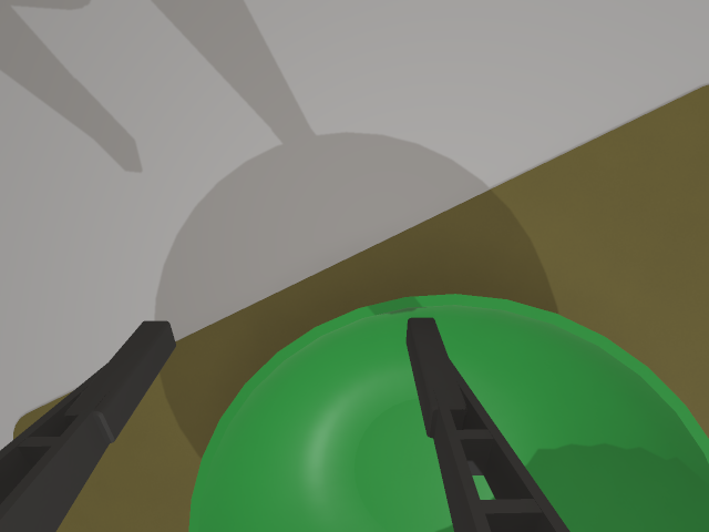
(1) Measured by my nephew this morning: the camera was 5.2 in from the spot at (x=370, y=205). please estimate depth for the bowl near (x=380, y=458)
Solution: 5.2 in.
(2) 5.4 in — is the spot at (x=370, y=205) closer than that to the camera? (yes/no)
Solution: Yes.
